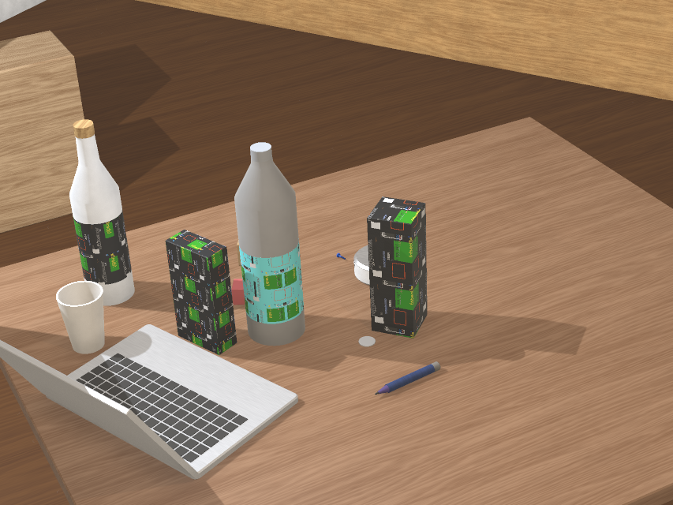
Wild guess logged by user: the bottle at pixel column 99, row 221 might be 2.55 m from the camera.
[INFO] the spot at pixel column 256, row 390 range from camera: 1.85 m
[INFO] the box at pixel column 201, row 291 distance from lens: 1.91 m
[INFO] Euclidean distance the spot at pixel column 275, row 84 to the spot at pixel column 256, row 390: 2.98 m
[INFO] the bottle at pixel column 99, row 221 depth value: 2 m
